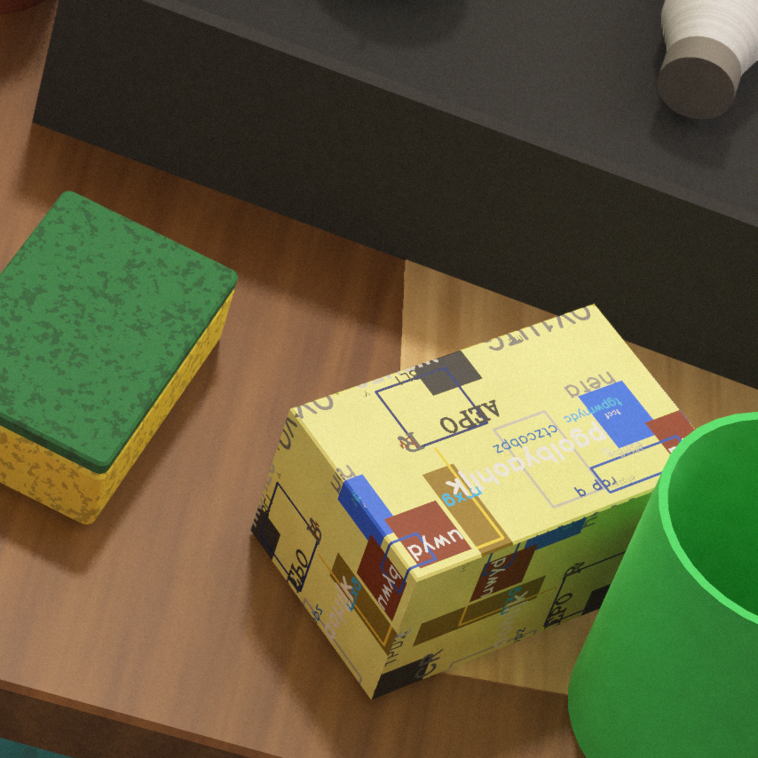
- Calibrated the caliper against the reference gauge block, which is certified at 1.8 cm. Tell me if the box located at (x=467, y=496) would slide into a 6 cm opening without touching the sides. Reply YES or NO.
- NO.
